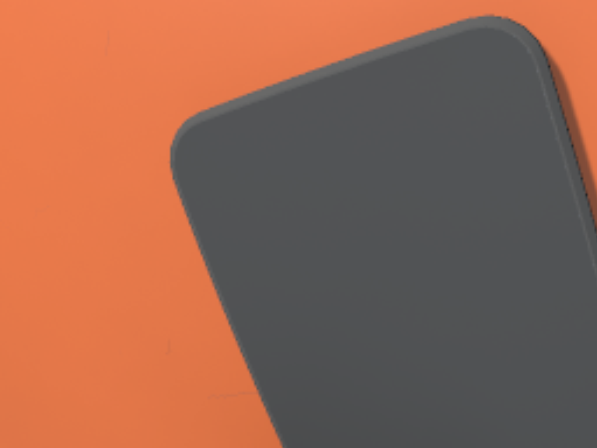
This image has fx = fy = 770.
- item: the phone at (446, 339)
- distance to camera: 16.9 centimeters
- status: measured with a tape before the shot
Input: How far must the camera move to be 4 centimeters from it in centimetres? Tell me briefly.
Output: That would be 12.9 centimeters.
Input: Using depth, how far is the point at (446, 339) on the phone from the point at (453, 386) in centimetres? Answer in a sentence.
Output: In the real scene, the point at (446, 339) on the phone and the point at (453, 386) are separated by 1.2 centimeters, point to point.
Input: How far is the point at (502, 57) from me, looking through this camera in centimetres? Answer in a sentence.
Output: The point at (502, 57) has a depth from the camera of 14.8 centimeters.
